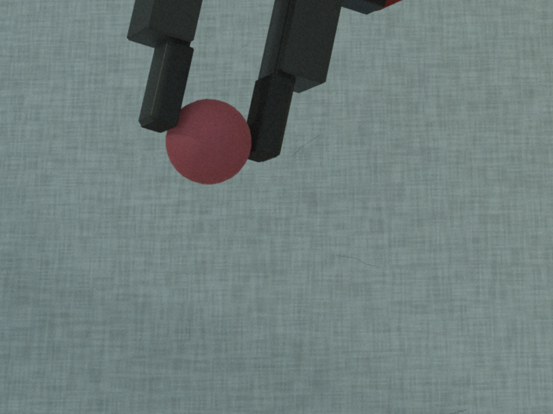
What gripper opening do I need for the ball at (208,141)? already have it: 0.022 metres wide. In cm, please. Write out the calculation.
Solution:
Actual span = 2.2 cm (as stated)
There's nothing to calculate: the width is 2.2 cm.
